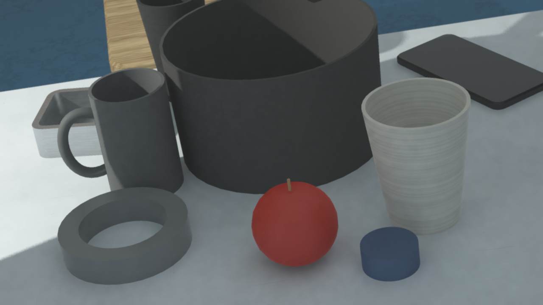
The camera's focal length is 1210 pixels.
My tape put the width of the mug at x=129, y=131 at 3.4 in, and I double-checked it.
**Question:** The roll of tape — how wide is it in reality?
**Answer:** About 3.5 in

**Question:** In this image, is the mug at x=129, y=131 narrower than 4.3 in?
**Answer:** Yes

